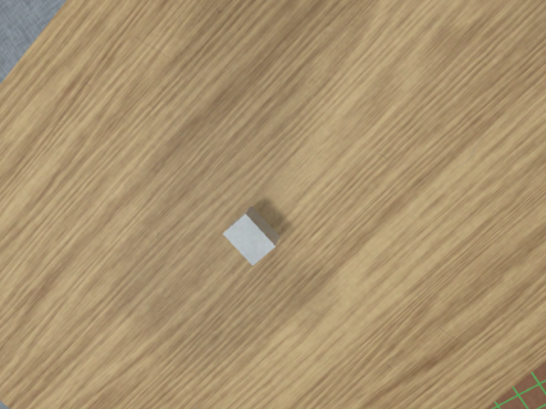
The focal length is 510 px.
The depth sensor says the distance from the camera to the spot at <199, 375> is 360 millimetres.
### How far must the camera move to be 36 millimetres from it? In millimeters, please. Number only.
324

